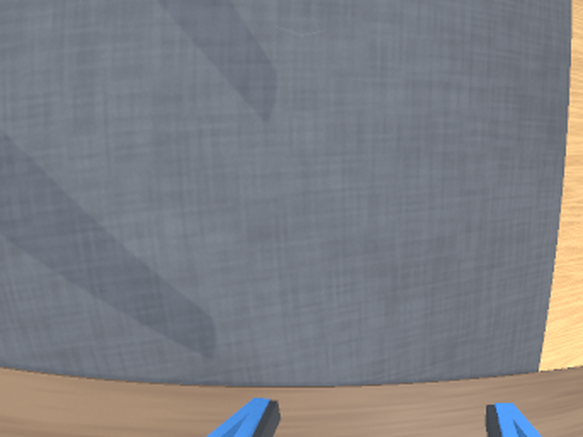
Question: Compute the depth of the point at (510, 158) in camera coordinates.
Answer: 0.115 m

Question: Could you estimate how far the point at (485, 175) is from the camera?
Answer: 0.114 m

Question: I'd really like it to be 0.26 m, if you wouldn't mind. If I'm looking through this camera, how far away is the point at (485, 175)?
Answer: 0.114 m

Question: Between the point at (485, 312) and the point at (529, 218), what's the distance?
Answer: 0.031 m

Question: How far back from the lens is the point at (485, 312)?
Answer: 0.125 m

